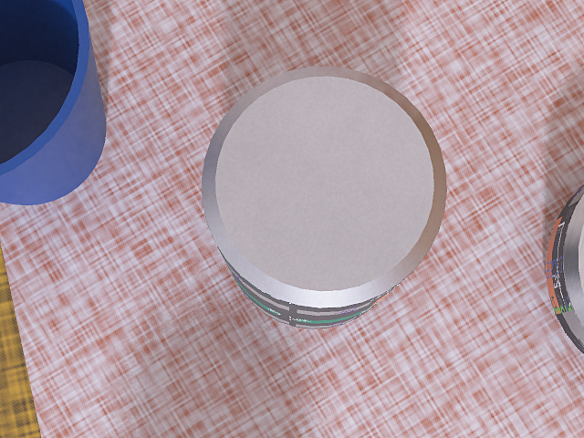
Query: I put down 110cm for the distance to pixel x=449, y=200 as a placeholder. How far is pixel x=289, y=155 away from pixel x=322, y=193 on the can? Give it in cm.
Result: 1.4 cm
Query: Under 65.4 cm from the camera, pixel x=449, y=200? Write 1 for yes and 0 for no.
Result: 1
